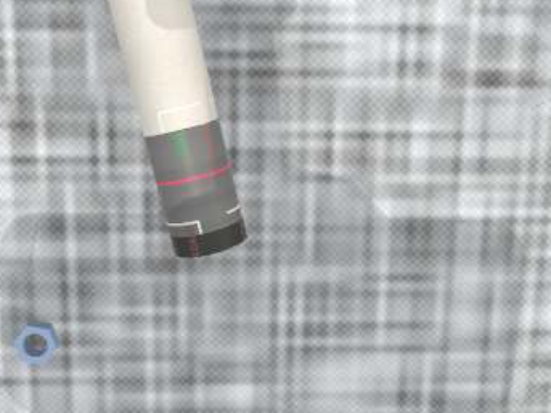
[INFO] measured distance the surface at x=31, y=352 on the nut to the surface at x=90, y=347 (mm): 15
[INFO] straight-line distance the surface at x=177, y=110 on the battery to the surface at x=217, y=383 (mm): 76
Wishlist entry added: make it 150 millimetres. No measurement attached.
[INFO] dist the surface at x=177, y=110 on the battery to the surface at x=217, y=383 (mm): 76
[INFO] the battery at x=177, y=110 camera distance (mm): 185
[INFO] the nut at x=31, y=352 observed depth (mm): 209
